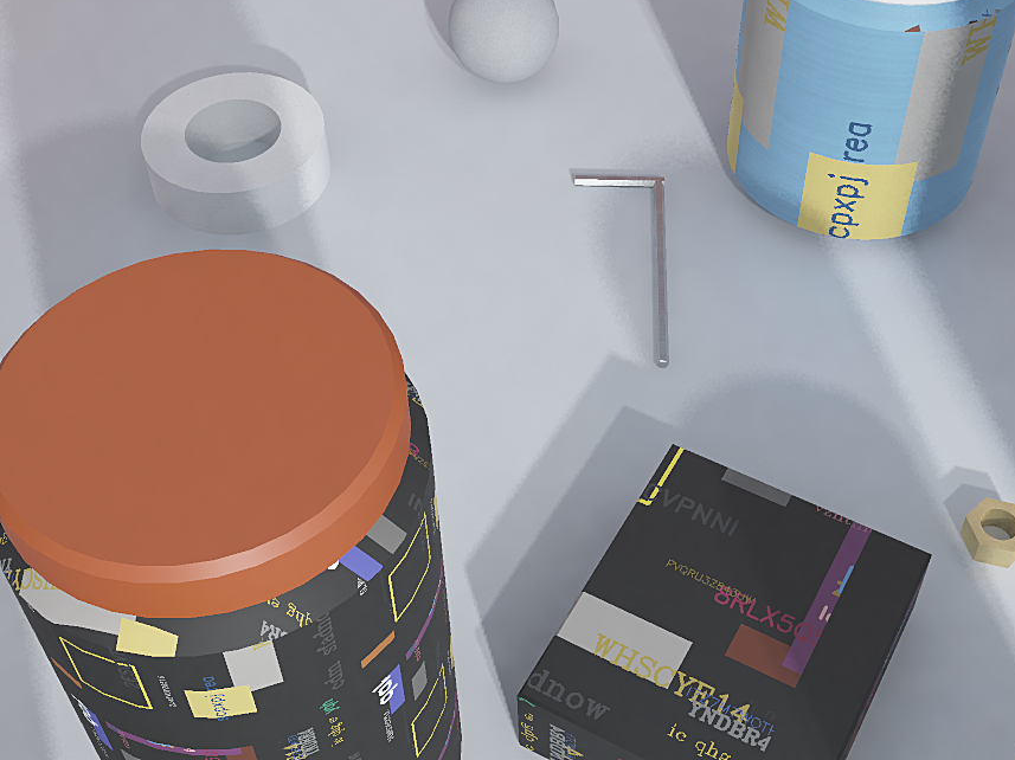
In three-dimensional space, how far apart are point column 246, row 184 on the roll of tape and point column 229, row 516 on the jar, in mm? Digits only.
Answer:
253
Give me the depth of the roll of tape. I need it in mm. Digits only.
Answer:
484
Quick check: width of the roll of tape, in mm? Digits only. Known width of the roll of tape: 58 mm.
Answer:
58
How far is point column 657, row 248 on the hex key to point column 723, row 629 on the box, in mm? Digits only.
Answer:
155
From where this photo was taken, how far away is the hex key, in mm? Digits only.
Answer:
484
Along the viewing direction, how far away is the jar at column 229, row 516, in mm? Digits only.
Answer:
246
